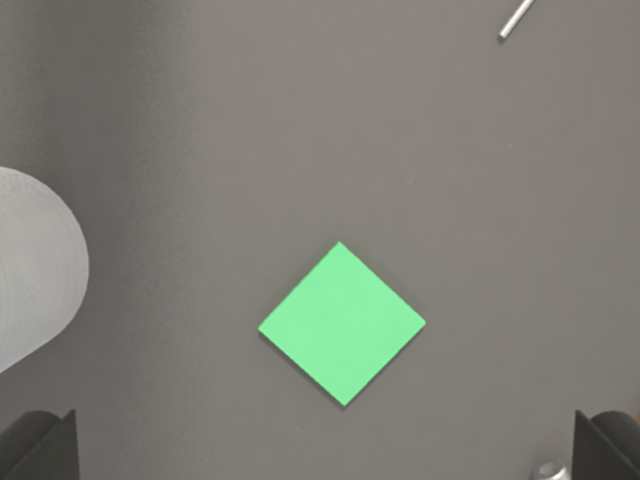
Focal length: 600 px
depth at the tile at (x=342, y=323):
26.7 cm
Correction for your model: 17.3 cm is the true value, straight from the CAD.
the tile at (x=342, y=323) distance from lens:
17.3 cm
